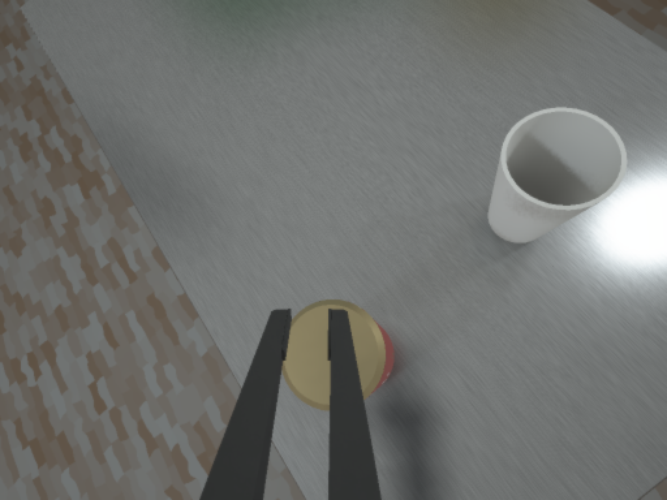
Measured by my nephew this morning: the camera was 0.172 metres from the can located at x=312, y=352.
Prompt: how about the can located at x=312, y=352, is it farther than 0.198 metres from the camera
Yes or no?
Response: No

